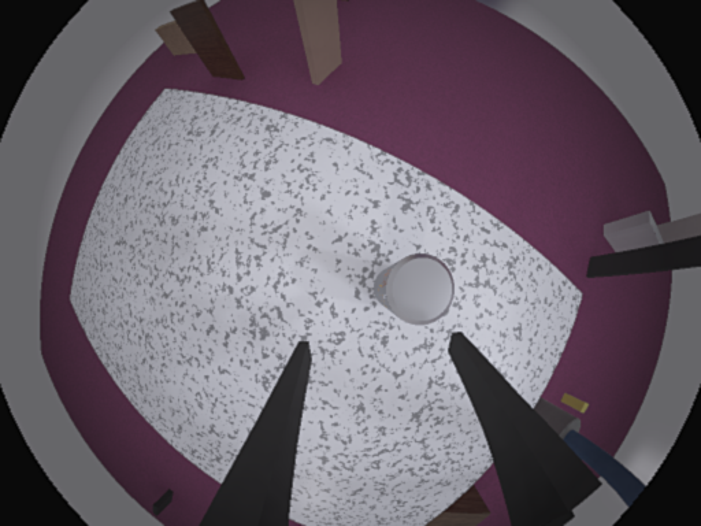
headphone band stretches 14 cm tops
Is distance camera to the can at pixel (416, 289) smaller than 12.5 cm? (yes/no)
no

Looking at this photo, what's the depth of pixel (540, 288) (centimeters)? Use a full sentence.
The depth at pixel (540, 288) is 28.2 cm.

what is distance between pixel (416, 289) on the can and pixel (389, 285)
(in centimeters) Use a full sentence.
Measured point to point, pixel (416, 289) on the can and pixel (389, 285) are 2 cm apart.

